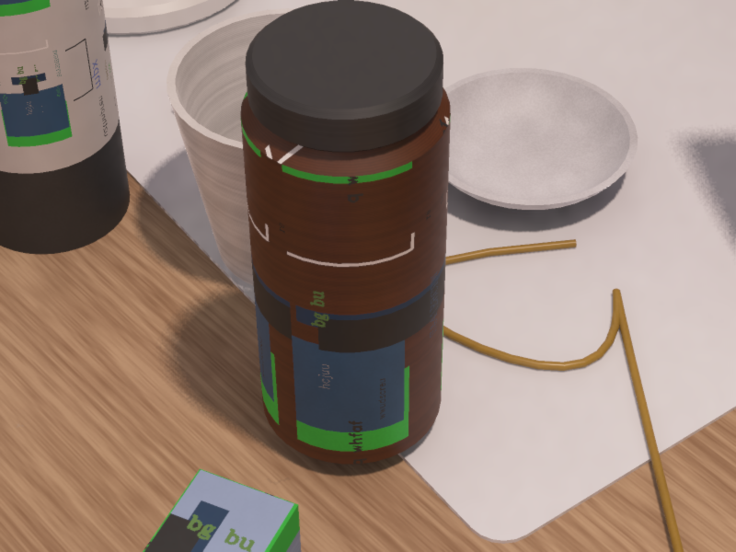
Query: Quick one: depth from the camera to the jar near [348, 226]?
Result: Estimated at 18.4 inches.
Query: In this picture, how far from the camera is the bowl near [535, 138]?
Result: It's about 26.1 inches away.
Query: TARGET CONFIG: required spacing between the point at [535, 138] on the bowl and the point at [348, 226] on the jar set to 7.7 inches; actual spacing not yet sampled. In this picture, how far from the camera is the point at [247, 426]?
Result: It's roughly 22.1 inches from the lens.
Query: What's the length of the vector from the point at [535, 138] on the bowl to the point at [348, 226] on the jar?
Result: Approximately 8.4 inches.
